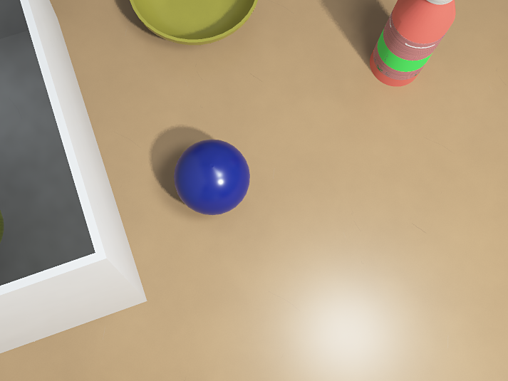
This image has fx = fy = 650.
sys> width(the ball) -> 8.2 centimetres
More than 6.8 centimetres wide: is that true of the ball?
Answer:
Yes
